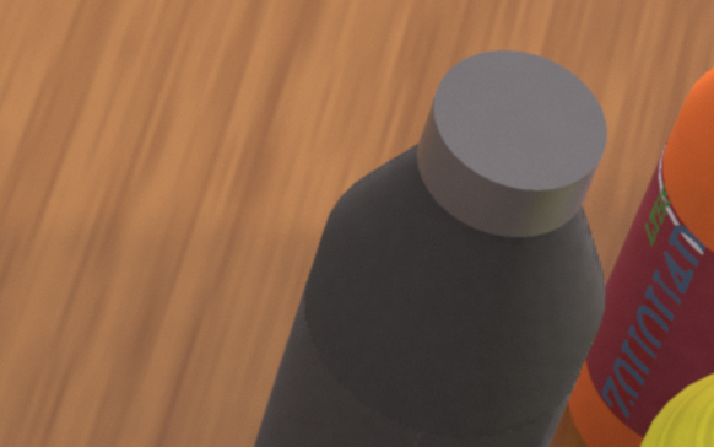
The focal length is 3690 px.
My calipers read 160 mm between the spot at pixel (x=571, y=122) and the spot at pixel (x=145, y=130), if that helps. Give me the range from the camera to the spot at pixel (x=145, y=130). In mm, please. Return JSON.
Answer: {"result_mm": 687}
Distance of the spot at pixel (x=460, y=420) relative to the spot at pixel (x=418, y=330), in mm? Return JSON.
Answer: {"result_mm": 18}
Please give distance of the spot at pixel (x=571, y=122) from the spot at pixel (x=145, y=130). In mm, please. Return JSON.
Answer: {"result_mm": 160}
